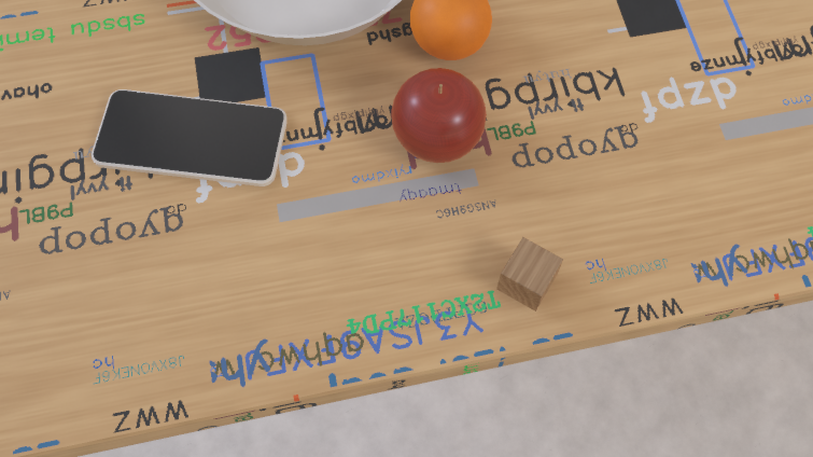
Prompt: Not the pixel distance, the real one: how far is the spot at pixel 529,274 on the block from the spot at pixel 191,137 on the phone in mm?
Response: Approximately 306 mm

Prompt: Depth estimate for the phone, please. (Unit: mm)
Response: Approximately 788 mm

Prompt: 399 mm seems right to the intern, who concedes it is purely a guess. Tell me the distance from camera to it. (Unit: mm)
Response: Approximately 788 mm

